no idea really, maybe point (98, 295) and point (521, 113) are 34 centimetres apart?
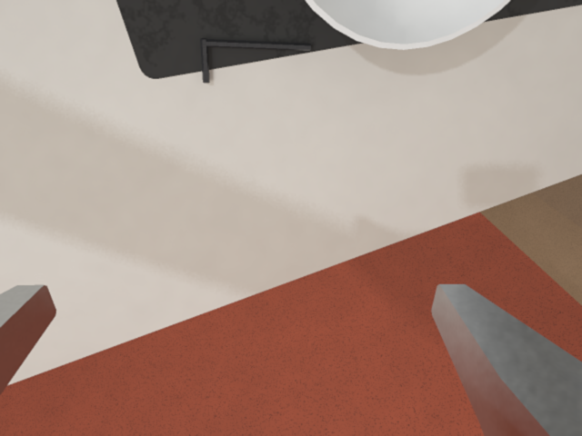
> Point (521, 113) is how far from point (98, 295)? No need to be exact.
40 centimetres.
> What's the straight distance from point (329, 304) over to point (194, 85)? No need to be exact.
46 centimetres.
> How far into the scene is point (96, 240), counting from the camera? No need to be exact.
30 centimetres.
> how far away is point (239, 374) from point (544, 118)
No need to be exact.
51 centimetres.
